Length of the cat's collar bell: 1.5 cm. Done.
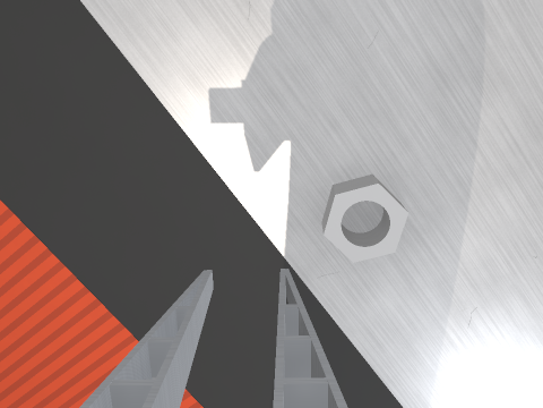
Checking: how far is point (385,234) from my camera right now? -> Point (385,234) sits about 23.8 cm away.
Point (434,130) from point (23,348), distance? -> Around 125.7 cm, point to point.
